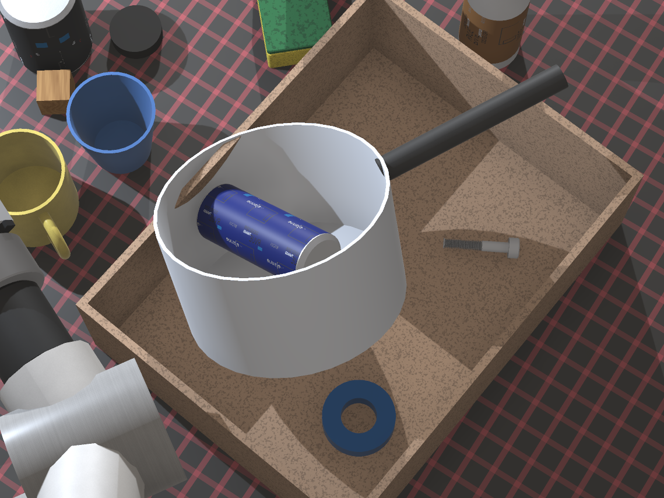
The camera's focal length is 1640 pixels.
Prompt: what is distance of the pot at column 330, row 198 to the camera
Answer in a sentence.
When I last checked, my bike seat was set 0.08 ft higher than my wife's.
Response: The pot at column 330, row 198 has a depth from the camera of 4.8 ft.

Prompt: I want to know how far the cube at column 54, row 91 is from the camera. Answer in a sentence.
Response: Along the camera's viewing axis, the cube at column 54, row 91 is 5.1 ft out.

